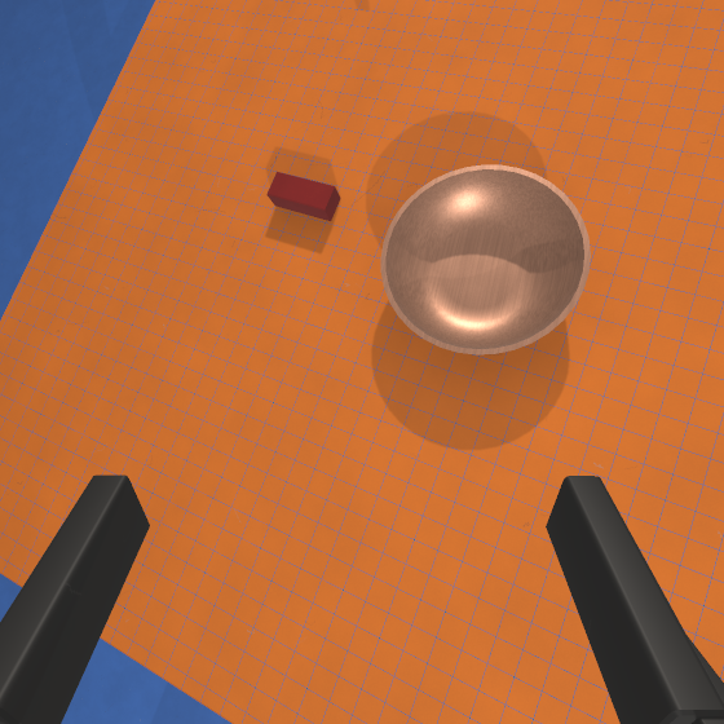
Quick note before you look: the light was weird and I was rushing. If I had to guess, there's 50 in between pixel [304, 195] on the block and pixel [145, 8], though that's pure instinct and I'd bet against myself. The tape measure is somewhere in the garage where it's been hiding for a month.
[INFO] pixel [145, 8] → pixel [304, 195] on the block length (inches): 68.5
